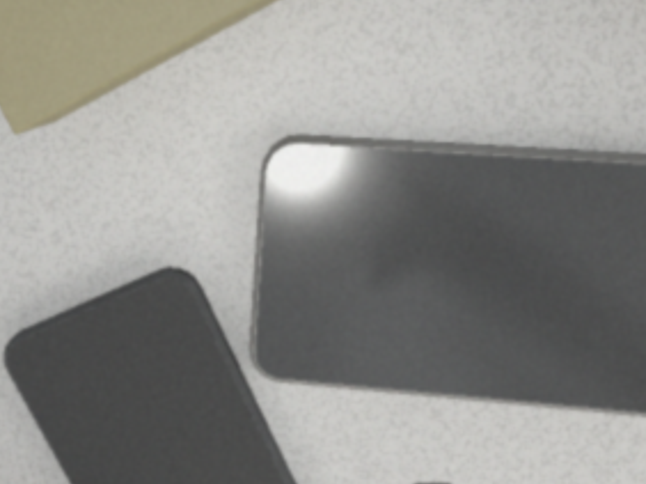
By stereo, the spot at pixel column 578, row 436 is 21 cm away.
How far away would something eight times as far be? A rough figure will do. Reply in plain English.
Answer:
Going by the figure you gave, it's 168 cm.
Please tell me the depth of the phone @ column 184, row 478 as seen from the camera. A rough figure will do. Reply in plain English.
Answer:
The depth is 21 cm.
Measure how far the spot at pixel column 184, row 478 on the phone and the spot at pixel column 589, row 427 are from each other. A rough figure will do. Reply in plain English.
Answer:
Straight line: 10 cm.
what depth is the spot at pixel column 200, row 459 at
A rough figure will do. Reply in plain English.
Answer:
The camera is 21 cm from the spot at pixel column 200, row 459.
